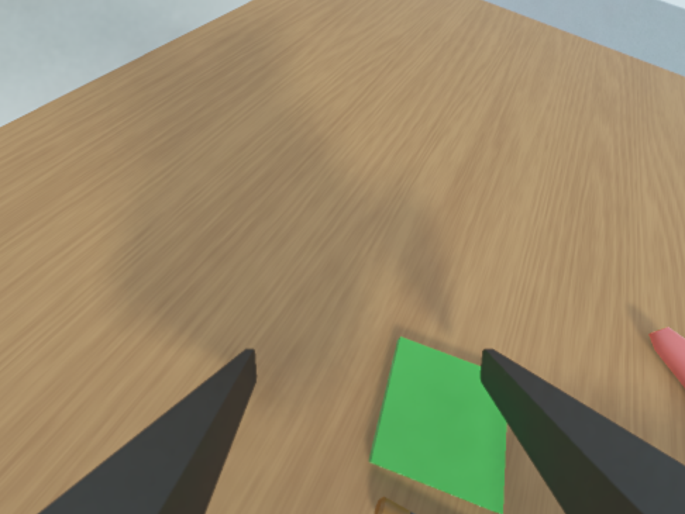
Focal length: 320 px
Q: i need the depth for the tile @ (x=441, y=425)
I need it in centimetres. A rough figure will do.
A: Approx. 12 cm.
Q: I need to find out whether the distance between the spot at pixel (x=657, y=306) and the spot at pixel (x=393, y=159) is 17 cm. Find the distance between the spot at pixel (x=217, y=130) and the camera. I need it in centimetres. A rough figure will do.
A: Approx. 19 cm.
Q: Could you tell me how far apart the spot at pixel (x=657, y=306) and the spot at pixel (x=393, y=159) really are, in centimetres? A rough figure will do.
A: Approx. 16 cm.
